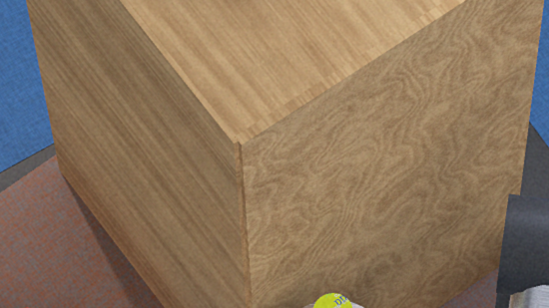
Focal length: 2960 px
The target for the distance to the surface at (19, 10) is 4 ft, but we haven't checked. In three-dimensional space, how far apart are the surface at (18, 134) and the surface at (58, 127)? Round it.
around 3 ft
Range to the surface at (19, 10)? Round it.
around 12 ft
